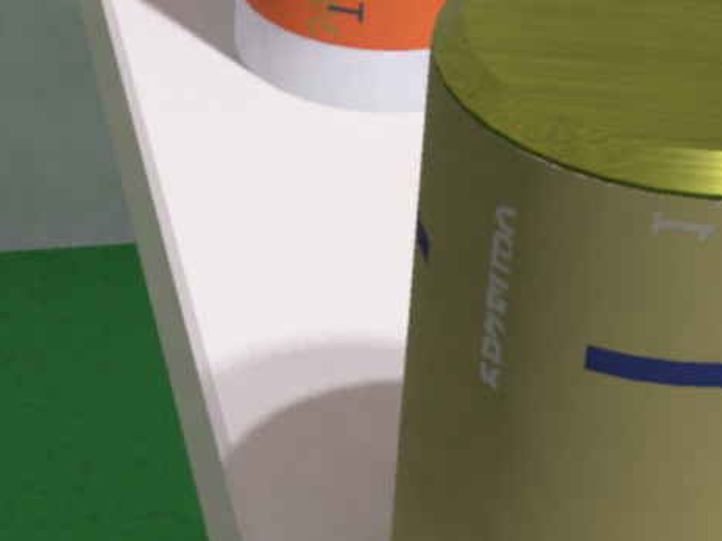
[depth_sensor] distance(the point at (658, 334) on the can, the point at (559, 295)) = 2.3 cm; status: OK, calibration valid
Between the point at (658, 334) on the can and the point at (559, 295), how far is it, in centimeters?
2.3 cm
